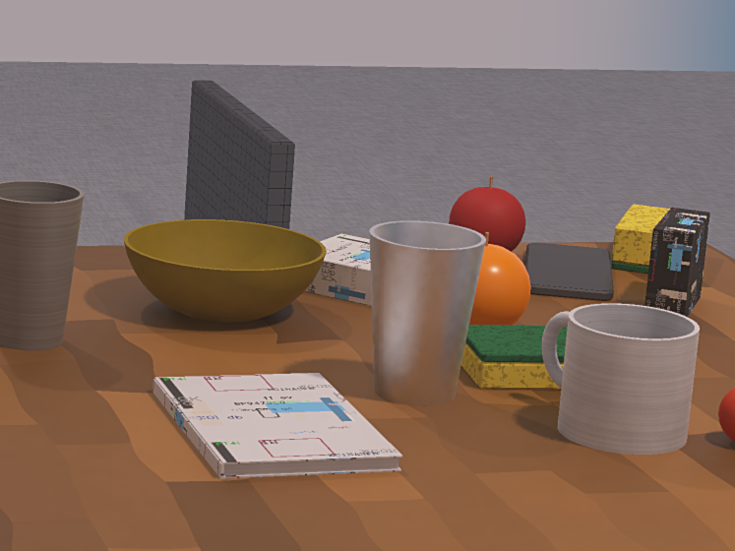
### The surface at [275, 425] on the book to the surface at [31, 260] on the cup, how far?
Going straight from the surface at [275, 425] on the book to the surface at [31, 260] on the cup covers 0.24 meters.

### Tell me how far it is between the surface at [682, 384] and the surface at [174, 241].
Between the surface at [682, 384] and the surface at [174, 241], the distance is 0.47 meters.

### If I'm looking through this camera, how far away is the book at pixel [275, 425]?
In camera coordinates, the book at pixel [275, 425] has a depth of 1.53 meters.

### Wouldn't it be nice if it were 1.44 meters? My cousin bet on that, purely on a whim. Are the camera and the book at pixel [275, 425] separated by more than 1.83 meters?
no

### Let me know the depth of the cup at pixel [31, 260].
Seen from the camera, the cup at pixel [31, 260] lies at a depth of 1.66 meters.

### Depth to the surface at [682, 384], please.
The camera depth at the surface at [682, 384] is 1.57 meters.

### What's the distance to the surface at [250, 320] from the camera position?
Along the camera's viewing axis, the surface at [250, 320] is 1.79 meters out.

